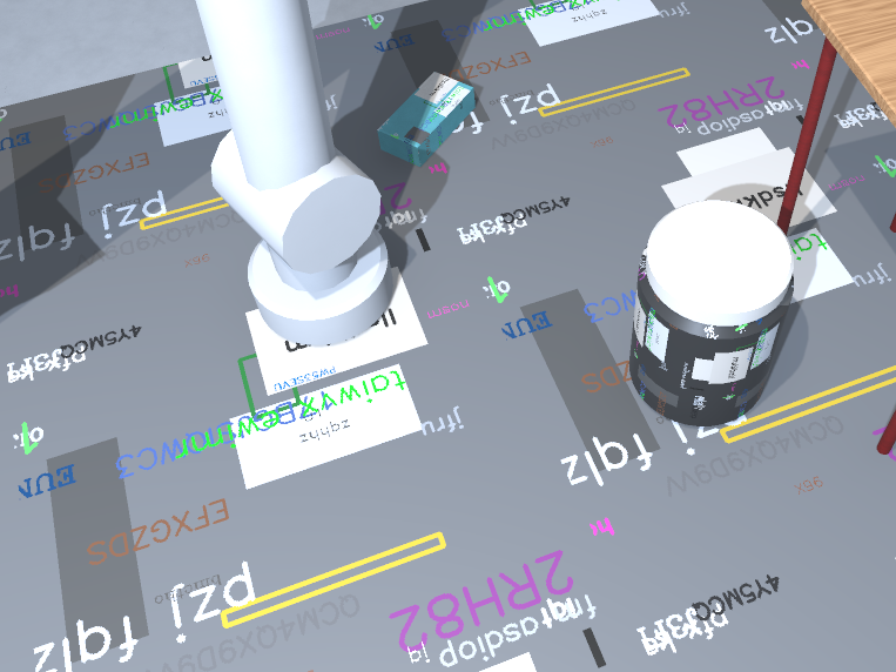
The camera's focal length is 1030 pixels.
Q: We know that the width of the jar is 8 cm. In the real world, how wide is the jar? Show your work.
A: Real size = 8.0 cm (as stated)
No estimate is needed, so the answer is 8.0 cm.
